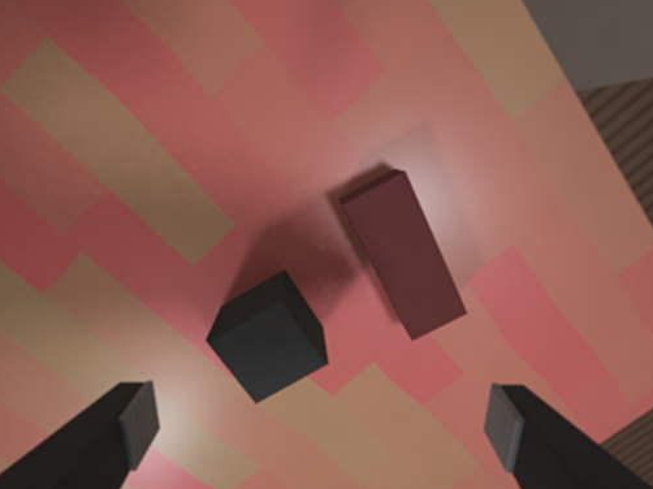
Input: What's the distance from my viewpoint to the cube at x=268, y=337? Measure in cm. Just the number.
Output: 15.6
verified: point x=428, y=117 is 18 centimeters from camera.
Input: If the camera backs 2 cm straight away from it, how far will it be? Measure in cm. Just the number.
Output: 20
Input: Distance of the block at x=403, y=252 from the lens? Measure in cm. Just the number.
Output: 17.6
